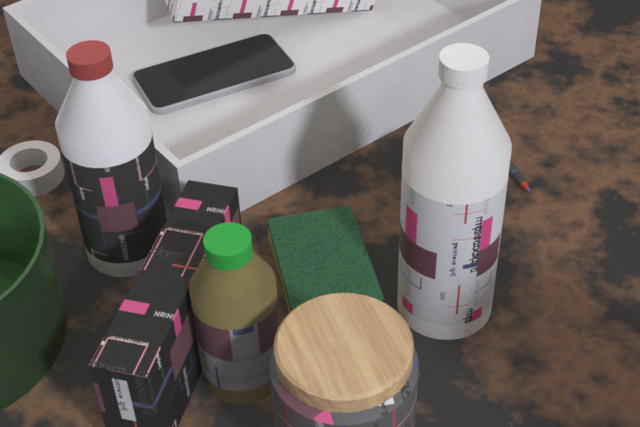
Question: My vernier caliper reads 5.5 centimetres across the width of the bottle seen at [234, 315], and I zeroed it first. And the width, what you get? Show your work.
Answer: Actual size = 5.5 cm (from the question)
No estimate is needed, so the answer is 5.5 cm.
